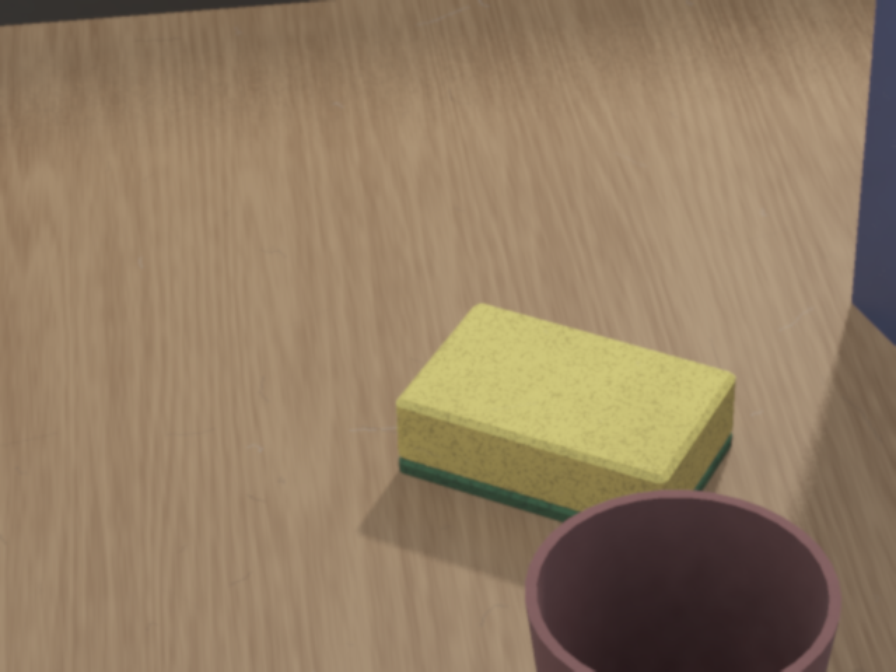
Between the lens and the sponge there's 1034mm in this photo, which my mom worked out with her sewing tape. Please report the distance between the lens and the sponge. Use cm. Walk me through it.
Distance = 103.4 cm (from the question)
Answer: 103.4 cm
